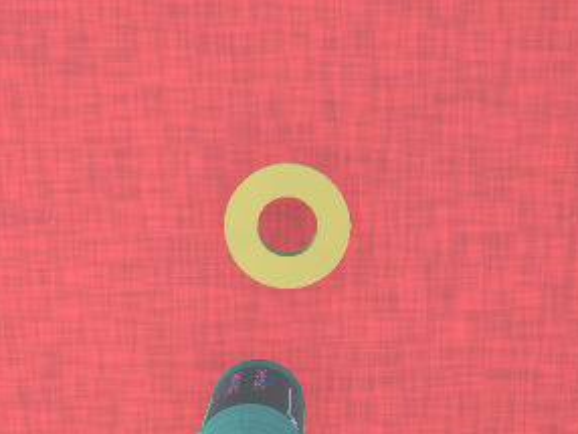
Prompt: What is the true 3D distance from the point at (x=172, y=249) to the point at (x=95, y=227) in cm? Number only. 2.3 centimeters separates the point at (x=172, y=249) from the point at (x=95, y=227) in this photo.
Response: 2.3

